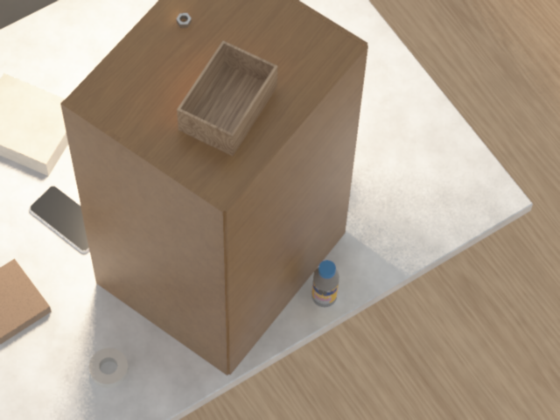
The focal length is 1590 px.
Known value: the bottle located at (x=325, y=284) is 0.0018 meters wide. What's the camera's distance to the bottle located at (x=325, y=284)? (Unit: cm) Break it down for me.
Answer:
0.0018 meters can't be right, so I'll go by the picture.
Actual size ~ 4.3 cm
Opposite edges: (313, 282), (338, 284)
Apparent size = sqrt((338 - 313)**2 + (284 - 282)**2) = 25 px
Depth = focal length * actual size / apparent size = 1590 * 4.3 / 25 = 273.5 cm
